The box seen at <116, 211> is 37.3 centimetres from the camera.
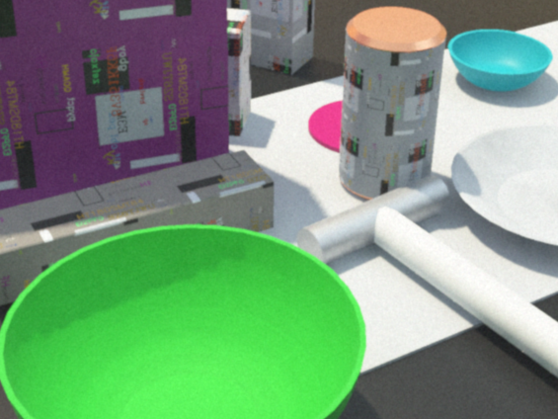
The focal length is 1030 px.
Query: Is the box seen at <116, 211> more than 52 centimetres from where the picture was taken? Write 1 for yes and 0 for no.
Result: 0
